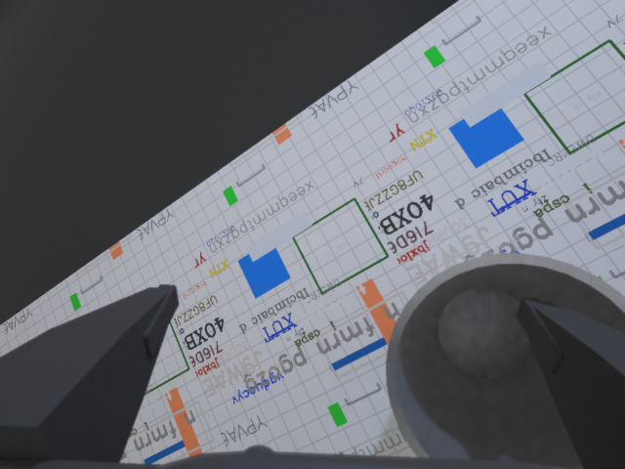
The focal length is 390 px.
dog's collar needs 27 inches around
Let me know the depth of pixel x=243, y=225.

~10.1 inches.

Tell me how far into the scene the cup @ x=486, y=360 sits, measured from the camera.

~7.9 inches.

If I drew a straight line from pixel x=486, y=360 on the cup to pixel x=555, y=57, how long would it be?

~6.4 inches.

